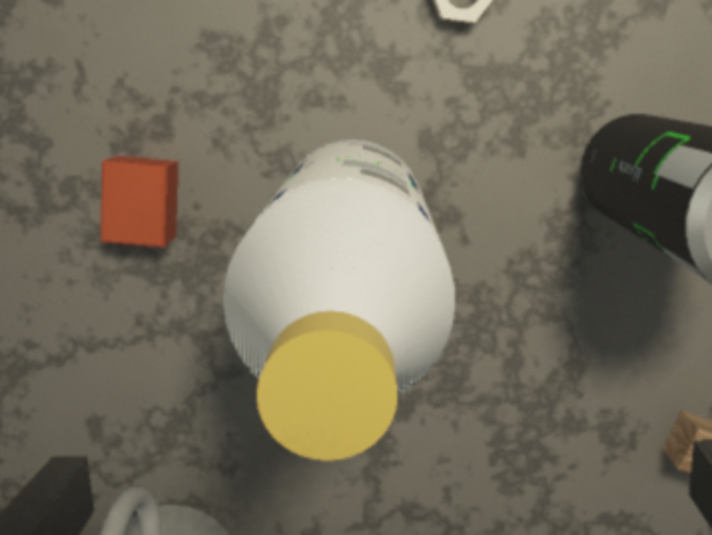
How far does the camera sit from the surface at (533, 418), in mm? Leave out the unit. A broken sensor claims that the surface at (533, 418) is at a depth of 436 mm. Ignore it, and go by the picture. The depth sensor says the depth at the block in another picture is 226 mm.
393
